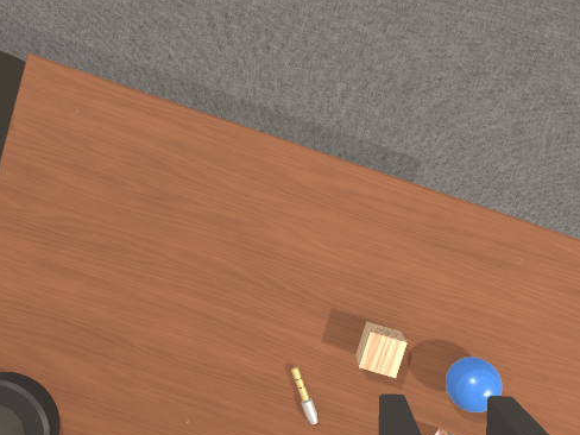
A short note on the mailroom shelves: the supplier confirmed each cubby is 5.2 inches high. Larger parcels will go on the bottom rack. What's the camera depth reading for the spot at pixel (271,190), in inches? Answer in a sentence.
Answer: The depth of the spot at pixel (271,190) is 15.7 inches.
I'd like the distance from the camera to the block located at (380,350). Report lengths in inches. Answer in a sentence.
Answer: In camera coordinates, the block located at (380,350) has a depth of 14.7 inches.
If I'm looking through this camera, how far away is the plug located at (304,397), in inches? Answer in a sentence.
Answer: Relative to the camera, the plug located at (304,397) sits at a depth of 15.8 inches.
